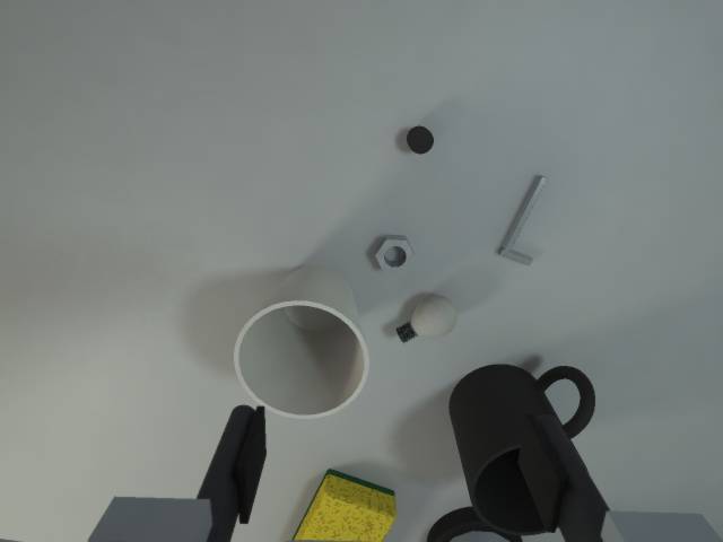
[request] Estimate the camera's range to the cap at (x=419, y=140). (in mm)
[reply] approx. 340 millimetres
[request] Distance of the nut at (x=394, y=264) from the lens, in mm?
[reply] approx. 379 millimetres
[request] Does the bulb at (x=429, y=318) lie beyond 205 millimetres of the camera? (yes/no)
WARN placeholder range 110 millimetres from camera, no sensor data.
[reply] yes
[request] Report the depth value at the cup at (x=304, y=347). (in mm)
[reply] approx. 385 millimetres
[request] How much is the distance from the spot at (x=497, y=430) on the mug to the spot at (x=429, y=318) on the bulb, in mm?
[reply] approx. 89 millimetres
